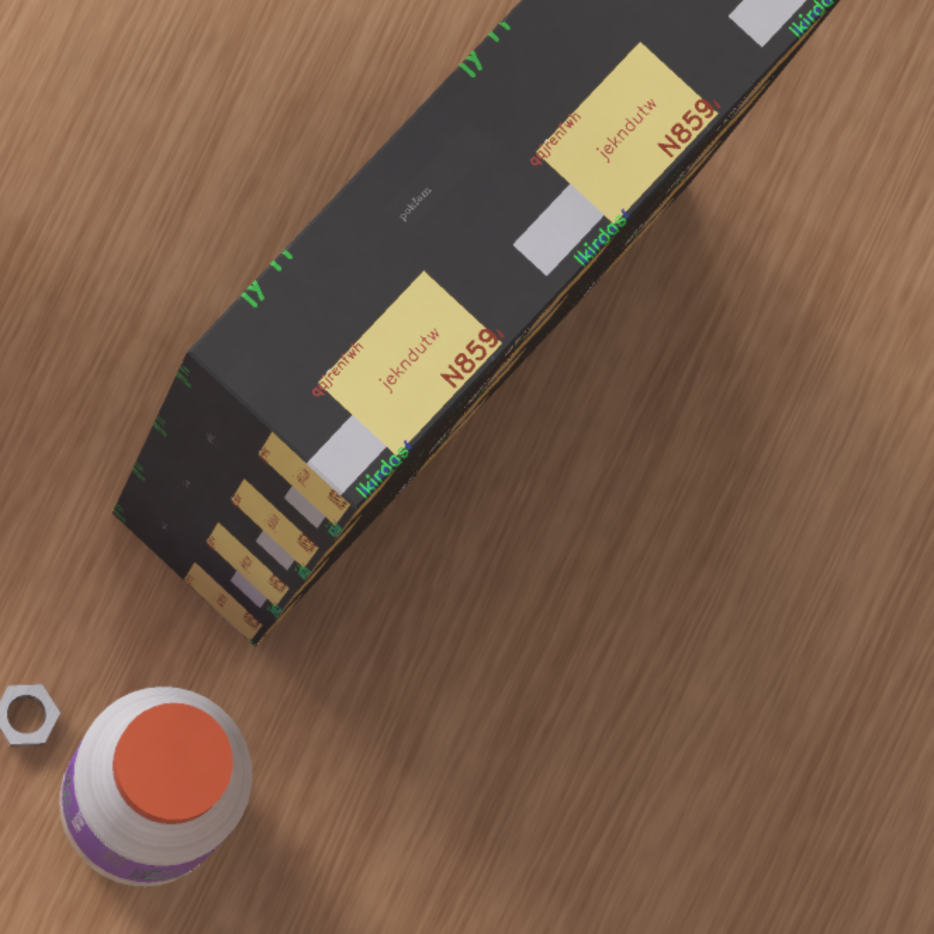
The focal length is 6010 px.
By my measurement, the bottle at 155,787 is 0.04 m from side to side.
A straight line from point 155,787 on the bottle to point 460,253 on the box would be 0.18 m long.
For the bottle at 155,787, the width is 0.04 m.
